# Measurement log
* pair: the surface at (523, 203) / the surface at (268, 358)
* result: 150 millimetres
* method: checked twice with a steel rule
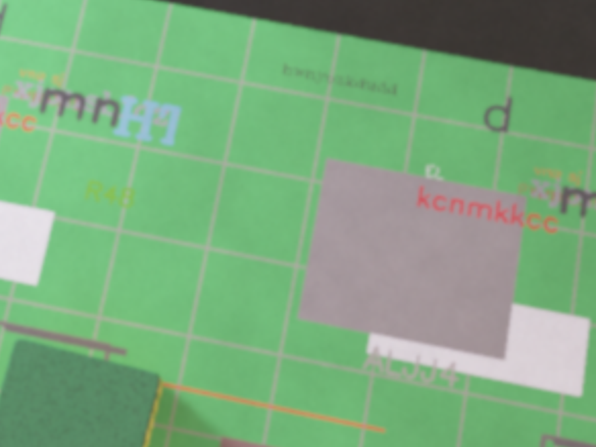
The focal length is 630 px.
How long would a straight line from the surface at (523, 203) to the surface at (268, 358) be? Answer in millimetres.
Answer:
150 millimetres
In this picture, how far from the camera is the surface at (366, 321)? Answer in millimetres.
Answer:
314 millimetres
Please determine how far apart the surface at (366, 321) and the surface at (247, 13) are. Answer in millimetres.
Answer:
593 millimetres
